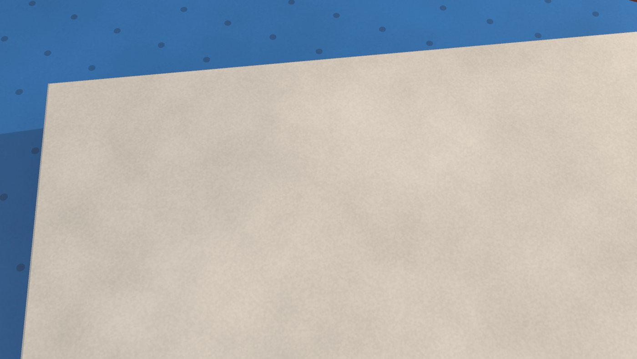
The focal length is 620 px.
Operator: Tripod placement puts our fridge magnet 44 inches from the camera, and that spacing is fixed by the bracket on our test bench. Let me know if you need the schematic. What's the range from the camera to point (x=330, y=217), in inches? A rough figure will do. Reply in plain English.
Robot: It's roughly 7 inches from the lens.
